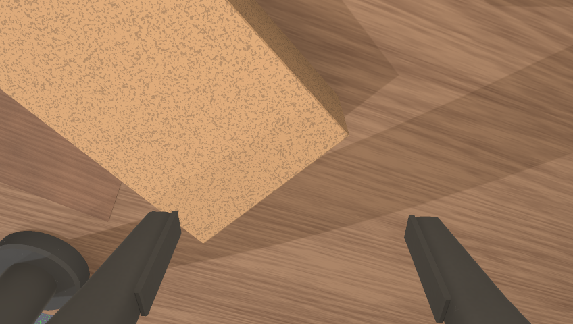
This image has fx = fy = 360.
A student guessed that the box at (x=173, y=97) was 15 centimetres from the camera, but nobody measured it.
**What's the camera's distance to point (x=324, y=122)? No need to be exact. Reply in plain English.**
Along the camera's viewing axis, point (x=324, y=122) is 21 centimetres out.

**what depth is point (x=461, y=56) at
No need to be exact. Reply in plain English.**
Along the camera's viewing axis, point (x=461, y=56) is 25 centimetres out.

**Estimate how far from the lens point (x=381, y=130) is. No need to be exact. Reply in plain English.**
The z-distance from the camera to point (x=381, y=130) is 28 centimetres.

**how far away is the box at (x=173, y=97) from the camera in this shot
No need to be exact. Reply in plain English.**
The depth of the box at (x=173, y=97) is 20 centimetres.

